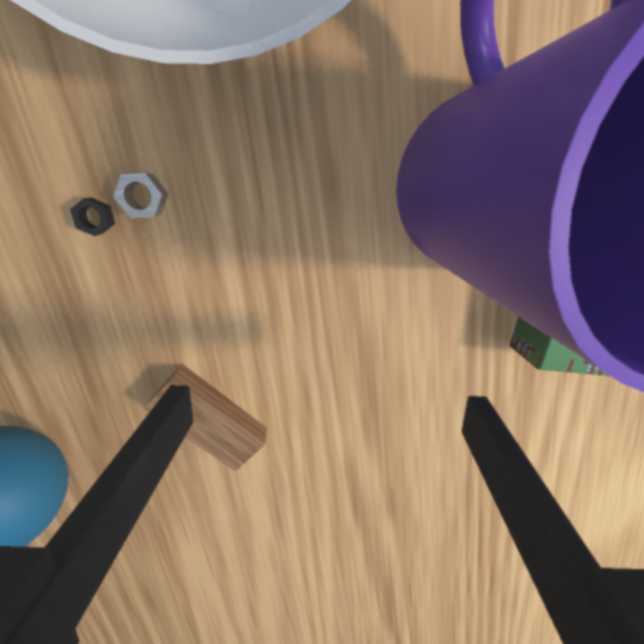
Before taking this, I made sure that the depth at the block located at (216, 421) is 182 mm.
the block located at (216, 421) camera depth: 182 mm.
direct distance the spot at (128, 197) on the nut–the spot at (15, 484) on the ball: 125 mm.
